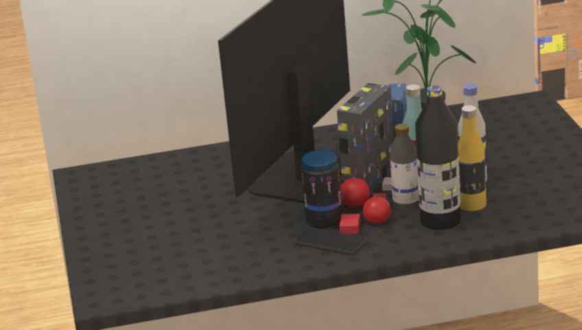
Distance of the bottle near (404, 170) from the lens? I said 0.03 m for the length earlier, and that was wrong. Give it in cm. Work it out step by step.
Real size ≈ 19.4 cm
Endpoints: (401, 123), (406, 209)
Apparent size = √((406 − 401)² + (209 − 123)²) = 86 px
Focal length ≈ 1560 px
Depth = focal length × real size ÷ apparent size = 1560 × 19.4 ÷ 86 = 351.9 cm
